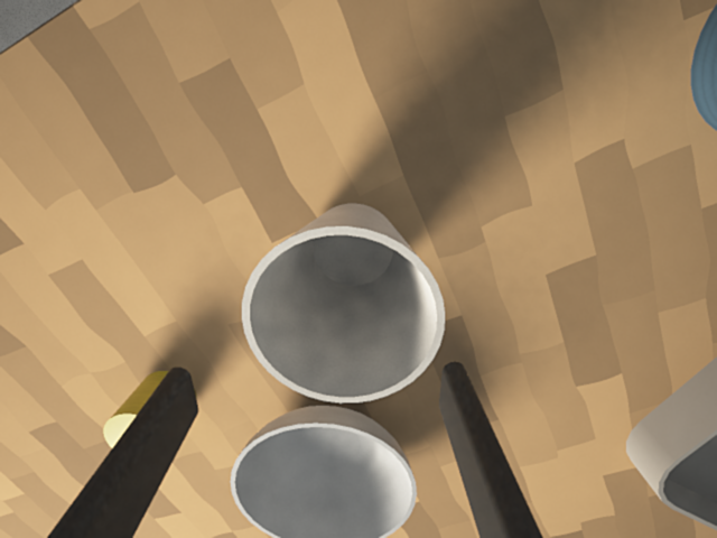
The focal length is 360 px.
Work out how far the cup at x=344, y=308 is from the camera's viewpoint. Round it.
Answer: 20 cm
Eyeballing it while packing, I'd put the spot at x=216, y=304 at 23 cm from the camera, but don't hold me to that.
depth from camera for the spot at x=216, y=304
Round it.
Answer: 24 cm
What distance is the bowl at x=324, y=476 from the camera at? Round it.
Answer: 29 cm
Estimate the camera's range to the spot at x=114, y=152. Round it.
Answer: 20 cm
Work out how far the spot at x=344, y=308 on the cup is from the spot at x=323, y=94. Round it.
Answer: 12 cm
